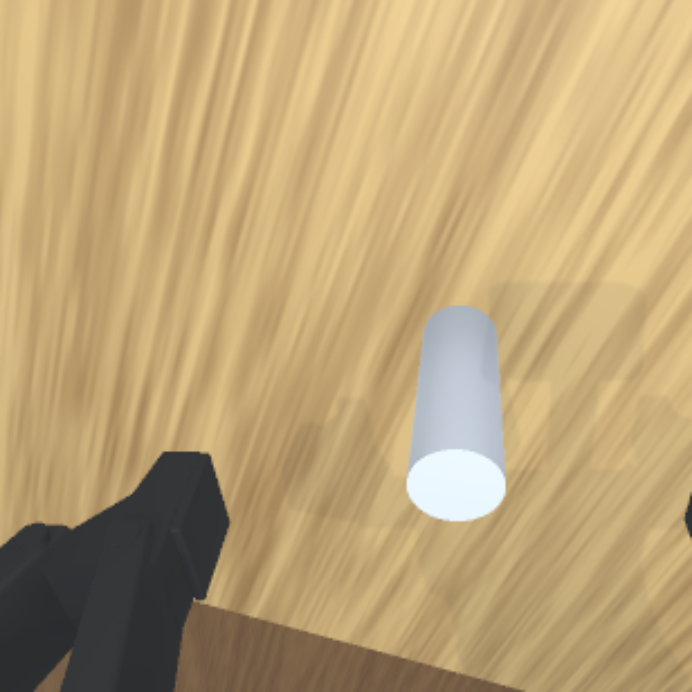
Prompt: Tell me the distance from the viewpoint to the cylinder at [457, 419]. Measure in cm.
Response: 17.7

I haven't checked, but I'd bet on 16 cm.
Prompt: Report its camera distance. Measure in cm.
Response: 17.7

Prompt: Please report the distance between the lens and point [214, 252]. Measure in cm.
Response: 22.8

